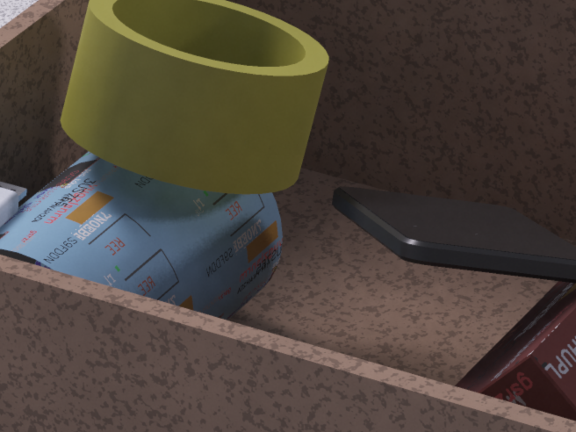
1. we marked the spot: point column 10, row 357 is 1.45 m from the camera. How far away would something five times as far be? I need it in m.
7.25 m
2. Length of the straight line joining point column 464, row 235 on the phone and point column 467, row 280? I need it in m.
~0.19 m
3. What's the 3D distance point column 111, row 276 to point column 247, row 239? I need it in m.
~0.08 m
